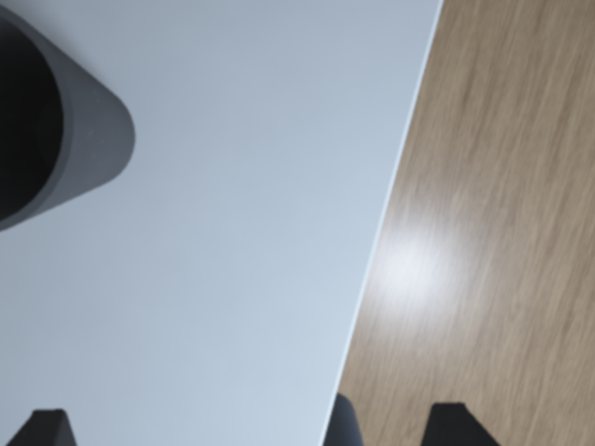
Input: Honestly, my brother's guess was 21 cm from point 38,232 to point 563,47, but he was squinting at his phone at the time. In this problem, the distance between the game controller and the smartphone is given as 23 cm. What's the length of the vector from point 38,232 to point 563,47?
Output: 88.3 cm
